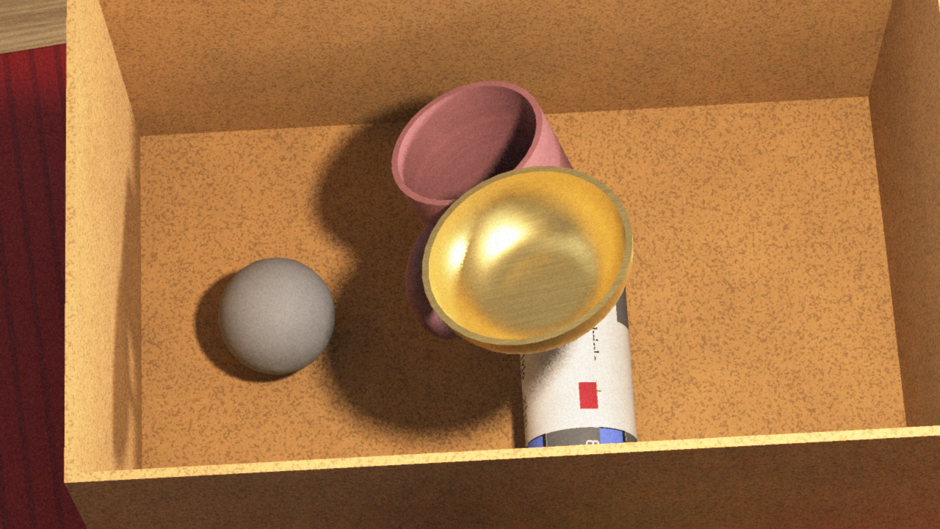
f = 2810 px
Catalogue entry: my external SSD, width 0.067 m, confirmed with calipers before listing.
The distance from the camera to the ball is 1.34 m.
